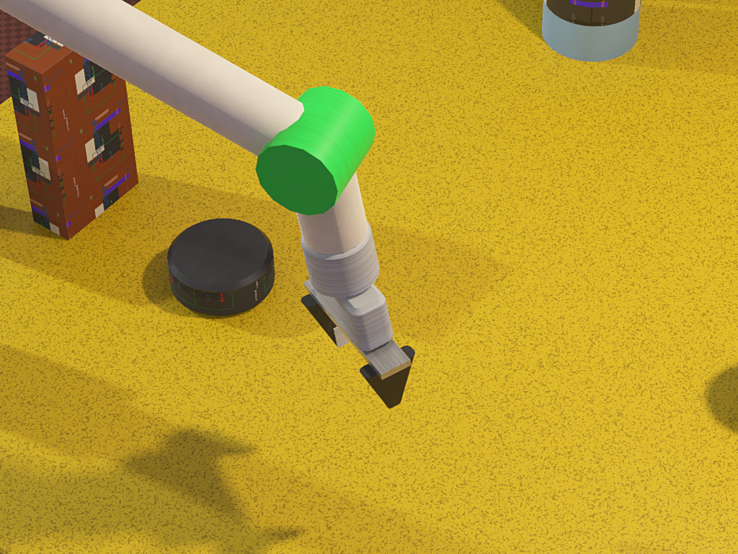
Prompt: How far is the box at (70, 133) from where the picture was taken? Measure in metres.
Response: 1.7 m

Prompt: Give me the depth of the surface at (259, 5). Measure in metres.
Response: 1.99 m

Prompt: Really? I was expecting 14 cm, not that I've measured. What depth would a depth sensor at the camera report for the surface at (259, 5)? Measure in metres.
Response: 1.99 m

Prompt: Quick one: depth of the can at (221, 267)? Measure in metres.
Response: 1.69 m

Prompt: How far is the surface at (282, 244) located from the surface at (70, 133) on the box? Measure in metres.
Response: 0.2 m

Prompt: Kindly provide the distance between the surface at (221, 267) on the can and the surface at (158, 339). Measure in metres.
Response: 0.08 m

